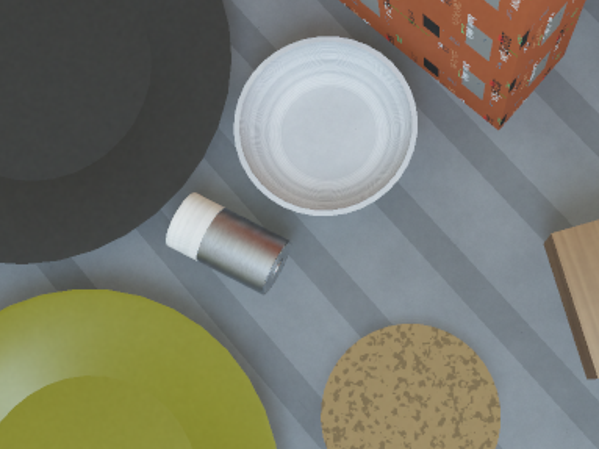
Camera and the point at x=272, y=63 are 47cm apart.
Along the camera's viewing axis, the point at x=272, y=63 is 47cm out.
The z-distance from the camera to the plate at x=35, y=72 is 49.7cm.
